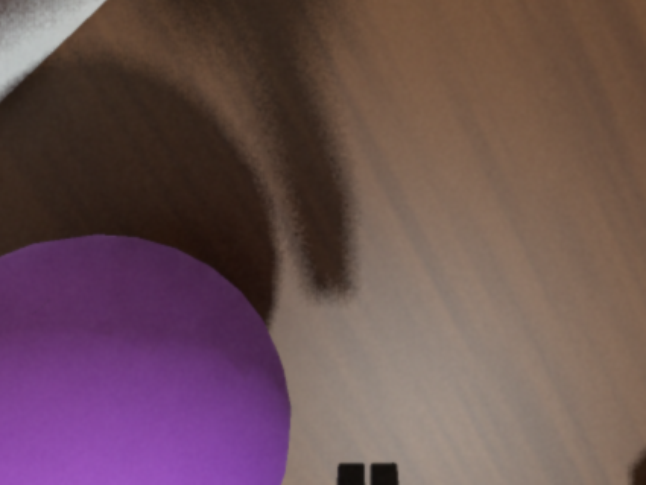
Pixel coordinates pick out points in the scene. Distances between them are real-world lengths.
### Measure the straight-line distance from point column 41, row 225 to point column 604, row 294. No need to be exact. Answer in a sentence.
A straight line from point column 41, row 225 to point column 604, row 294 would be 12 centimetres long.

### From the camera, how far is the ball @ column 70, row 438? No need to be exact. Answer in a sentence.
The depth of the ball @ column 70, row 438 is 8 centimetres.

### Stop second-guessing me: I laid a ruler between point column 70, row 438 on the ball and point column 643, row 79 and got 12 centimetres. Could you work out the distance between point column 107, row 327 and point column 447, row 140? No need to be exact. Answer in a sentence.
Between point column 107, row 327 and point column 447, row 140, the distance is 8 centimetres.

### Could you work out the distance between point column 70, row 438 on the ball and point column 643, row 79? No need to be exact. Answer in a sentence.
In the real scene, point column 70, row 438 on the ball and point column 643, row 79 are separated by 12 centimetres, point to point.

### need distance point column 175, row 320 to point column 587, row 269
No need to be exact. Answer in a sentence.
A string stretched from point column 175, row 320 to point column 587, row 269 would measure 9 centimetres.

